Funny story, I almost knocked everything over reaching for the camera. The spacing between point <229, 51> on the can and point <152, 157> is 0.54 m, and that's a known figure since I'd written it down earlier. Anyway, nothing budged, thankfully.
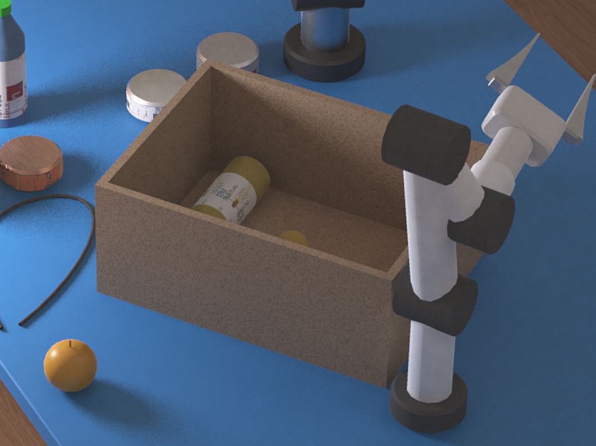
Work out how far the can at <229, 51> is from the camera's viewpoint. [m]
6.36
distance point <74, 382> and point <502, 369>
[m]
0.73
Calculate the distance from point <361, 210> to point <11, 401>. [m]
1.38
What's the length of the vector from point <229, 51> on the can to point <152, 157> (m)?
0.54
